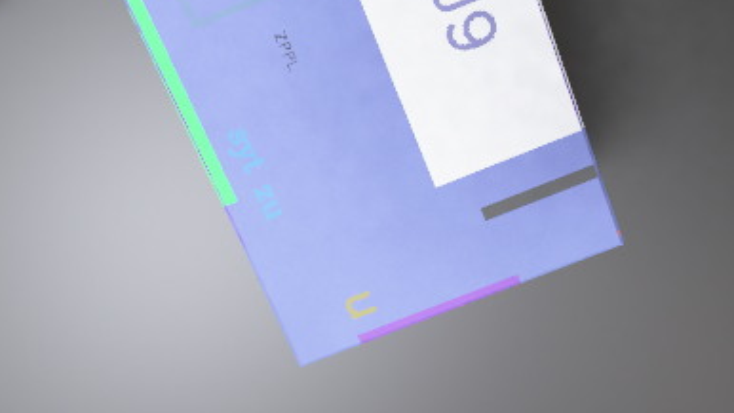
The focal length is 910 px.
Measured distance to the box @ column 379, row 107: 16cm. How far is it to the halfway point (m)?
0.08 metres
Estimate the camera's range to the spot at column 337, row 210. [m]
0.165 metres
